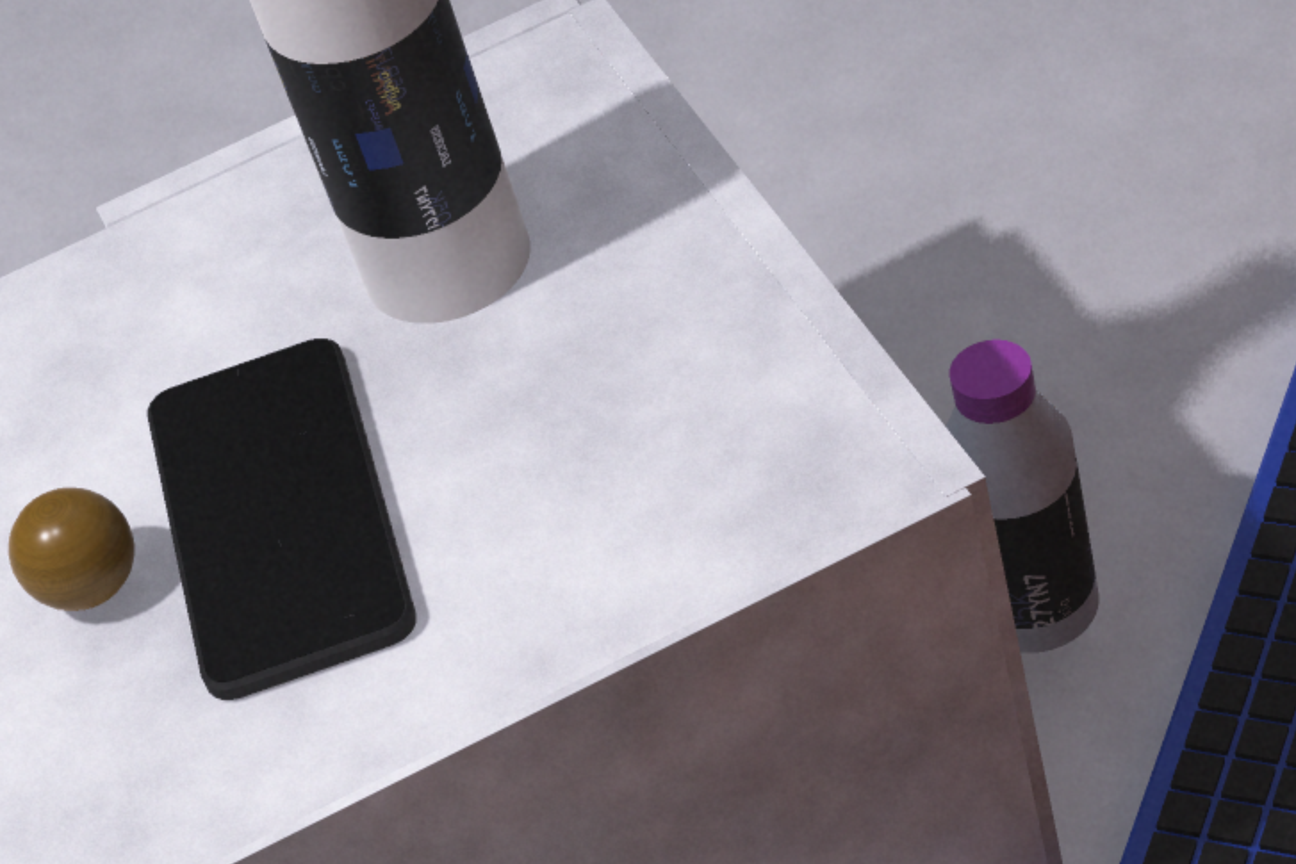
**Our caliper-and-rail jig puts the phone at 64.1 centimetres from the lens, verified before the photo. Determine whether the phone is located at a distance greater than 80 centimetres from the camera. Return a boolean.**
False

